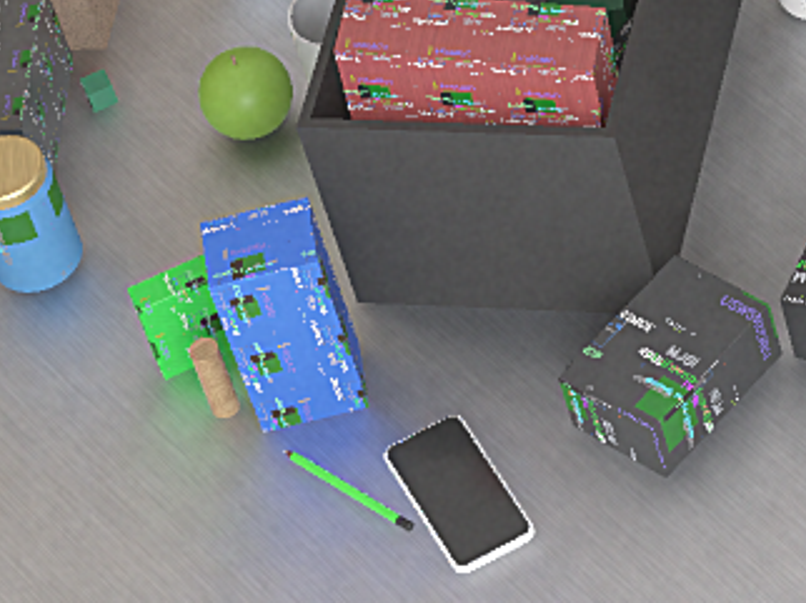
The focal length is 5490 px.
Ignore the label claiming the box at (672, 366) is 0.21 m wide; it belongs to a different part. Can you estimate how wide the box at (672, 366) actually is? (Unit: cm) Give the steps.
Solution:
Depth ≈ 430.4 cm
Edge pixels: (601, 439), (739, 291)
Apparent size = √((739 − 601)² + (439 − 291)²) = 202 px
Actual size = depth × apparent size / focal length = 430.4 × 202 / 5490 = 15.8 cm
